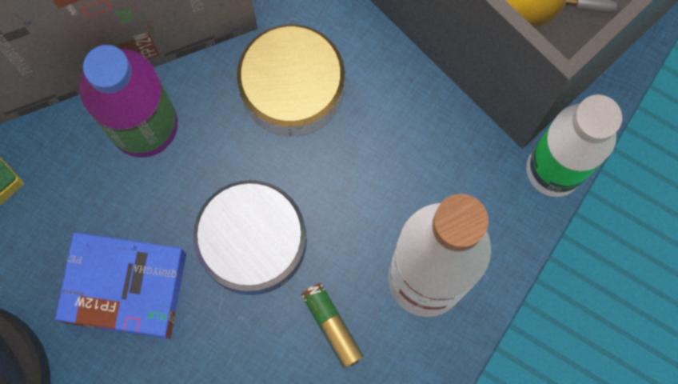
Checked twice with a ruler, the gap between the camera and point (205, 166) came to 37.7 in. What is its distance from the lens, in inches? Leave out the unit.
37.7
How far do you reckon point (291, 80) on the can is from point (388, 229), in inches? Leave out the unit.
6.4
